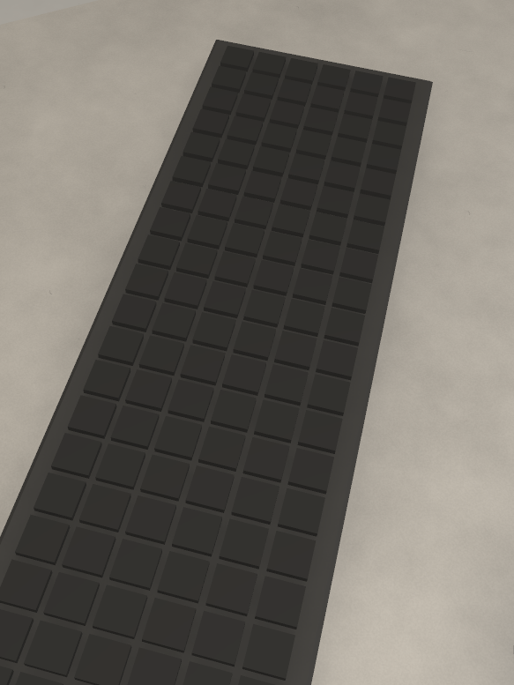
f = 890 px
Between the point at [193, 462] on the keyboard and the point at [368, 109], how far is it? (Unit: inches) 9.3
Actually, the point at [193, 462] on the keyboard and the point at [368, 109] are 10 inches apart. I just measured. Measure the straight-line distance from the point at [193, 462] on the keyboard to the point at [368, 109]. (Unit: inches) 10
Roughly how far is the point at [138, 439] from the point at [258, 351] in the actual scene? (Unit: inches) 2.9
